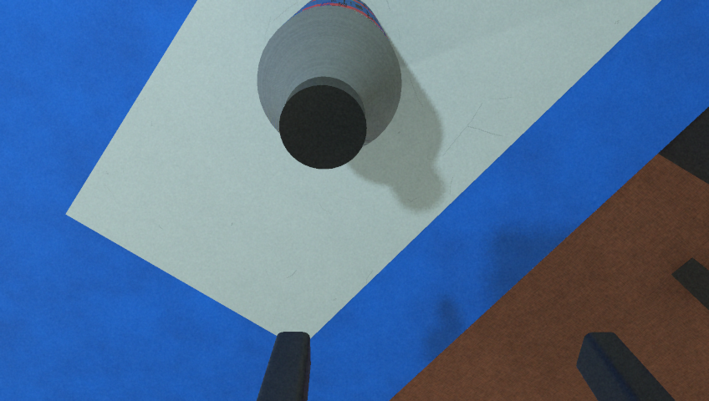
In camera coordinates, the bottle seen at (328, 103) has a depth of 15.1cm.
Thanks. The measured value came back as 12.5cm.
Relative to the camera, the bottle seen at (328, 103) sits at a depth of 12.5cm.
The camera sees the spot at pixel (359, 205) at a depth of 32.8cm.
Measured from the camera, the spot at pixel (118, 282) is 35.7cm away.
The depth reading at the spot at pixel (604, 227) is 117cm.
